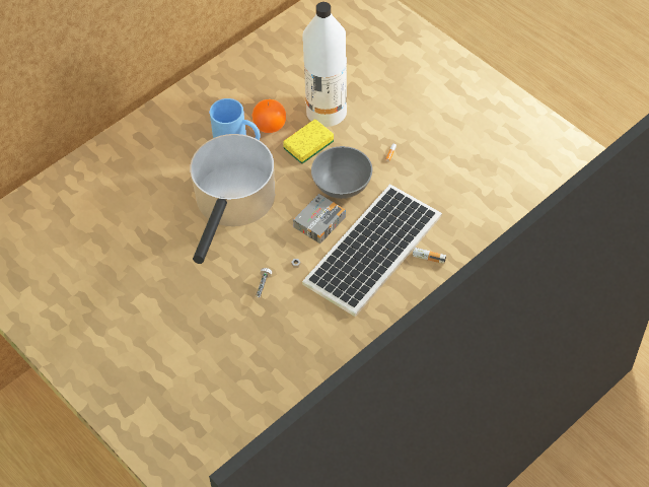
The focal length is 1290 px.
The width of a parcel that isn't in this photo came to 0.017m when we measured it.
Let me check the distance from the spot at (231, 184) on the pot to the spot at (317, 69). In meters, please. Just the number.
0.3

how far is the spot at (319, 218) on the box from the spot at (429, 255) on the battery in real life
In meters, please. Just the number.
0.23

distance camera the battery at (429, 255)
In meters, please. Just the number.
2.56

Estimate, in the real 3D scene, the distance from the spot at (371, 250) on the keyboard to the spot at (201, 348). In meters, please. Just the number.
0.39

